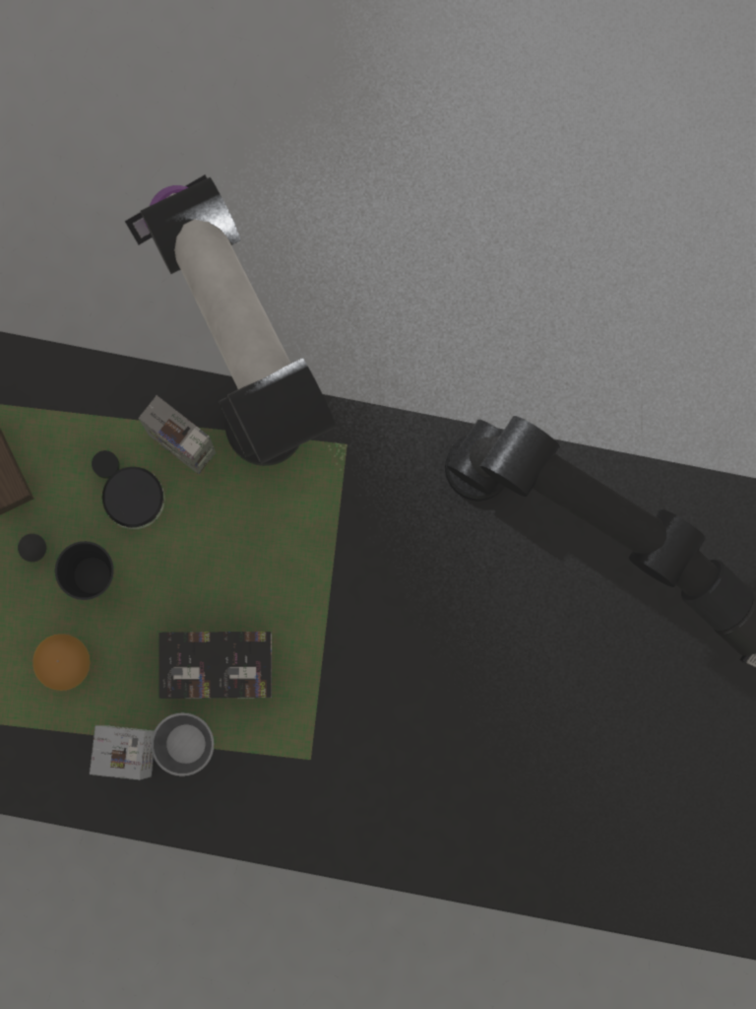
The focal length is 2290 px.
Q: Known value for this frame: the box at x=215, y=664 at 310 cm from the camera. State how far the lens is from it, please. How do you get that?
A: Depth = 310.0 cm (given)
No estimate is needed, so the answer is 310.0 cm.
